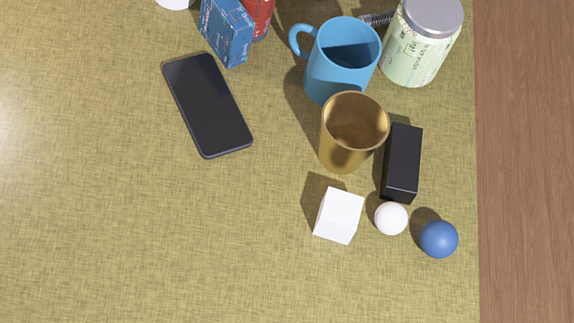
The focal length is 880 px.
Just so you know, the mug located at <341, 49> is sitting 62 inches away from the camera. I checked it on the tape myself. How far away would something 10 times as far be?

620 inches.

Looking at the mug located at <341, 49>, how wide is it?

Roughly 5.3 inches.

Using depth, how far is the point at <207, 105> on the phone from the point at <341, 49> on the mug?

Roughly 10.5 inches.

